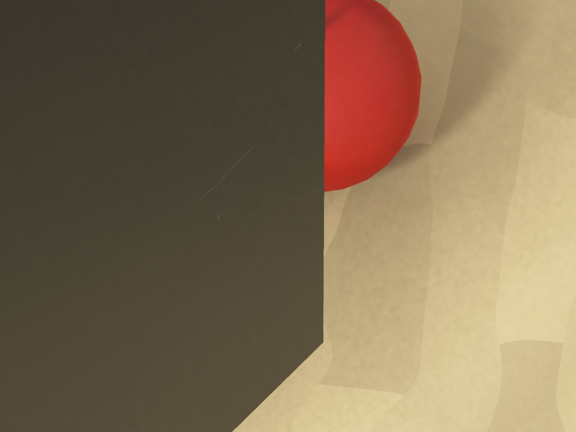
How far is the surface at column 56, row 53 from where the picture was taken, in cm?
I'd estimate 25.7 cm.
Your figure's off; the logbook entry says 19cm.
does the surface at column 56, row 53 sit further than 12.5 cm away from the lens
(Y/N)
Y
